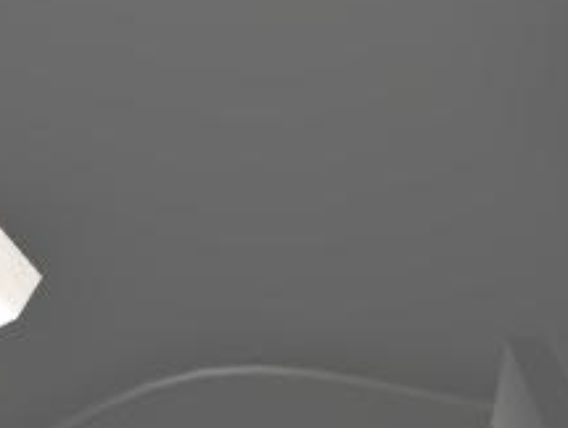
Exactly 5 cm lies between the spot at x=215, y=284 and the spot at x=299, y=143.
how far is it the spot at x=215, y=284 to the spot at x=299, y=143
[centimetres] 5 cm
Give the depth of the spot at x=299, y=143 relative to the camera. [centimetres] 18 cm
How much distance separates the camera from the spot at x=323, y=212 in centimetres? 19 cm
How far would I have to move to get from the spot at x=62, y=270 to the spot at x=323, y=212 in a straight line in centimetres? 8 cm
